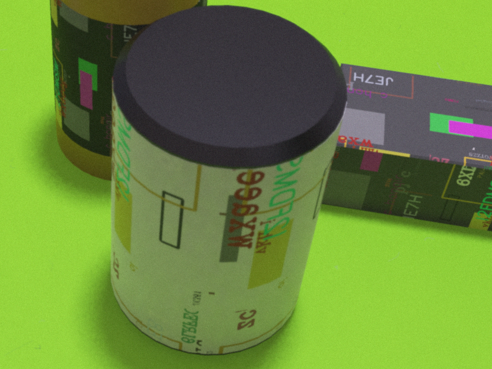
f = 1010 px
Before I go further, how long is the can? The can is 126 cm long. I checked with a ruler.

Roughly 126mm. The 126 cm figure must have the wrong number or unit.

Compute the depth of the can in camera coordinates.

297mm.

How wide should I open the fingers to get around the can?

71mm.

